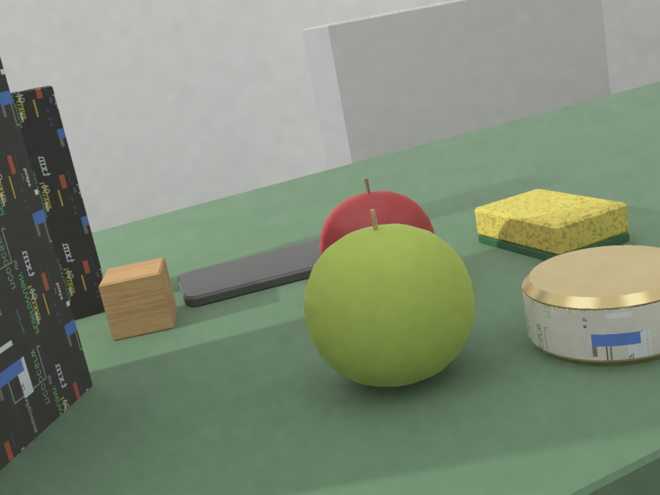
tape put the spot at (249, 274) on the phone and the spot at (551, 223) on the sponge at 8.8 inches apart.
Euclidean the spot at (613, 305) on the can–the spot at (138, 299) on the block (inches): 12.2
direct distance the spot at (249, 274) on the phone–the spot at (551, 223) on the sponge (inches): 8.8
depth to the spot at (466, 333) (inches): 15.6
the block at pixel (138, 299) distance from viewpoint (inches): 21.7
